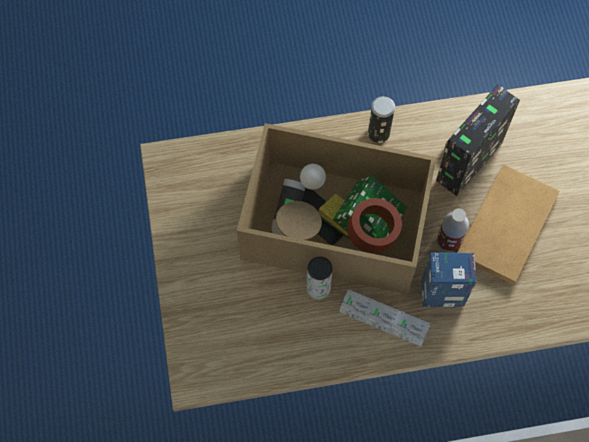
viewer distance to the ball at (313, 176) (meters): 2.2
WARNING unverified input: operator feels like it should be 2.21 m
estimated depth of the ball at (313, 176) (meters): 2.2
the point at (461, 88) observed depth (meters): 3.29
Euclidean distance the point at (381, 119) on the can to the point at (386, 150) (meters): 0.12
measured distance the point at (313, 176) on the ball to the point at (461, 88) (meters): 1.25
